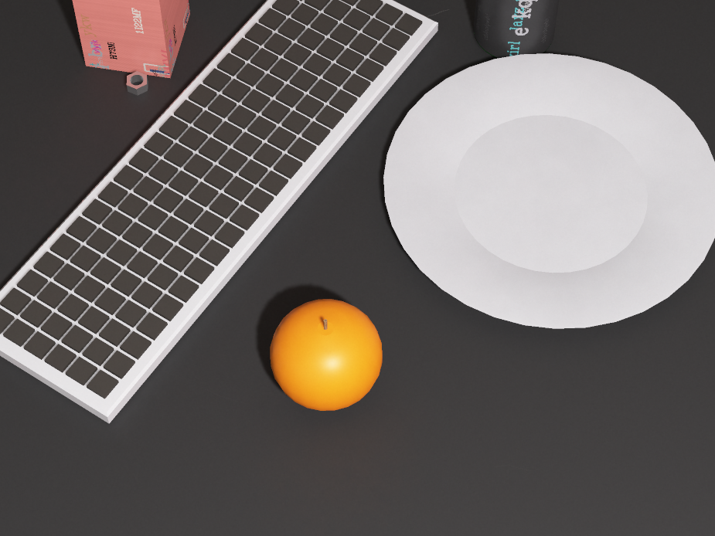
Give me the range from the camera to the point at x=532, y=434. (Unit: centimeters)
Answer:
120.2
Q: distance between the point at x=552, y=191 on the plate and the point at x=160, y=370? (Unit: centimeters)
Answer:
33
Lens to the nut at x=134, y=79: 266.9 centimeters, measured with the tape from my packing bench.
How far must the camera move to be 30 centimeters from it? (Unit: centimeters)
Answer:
236.9
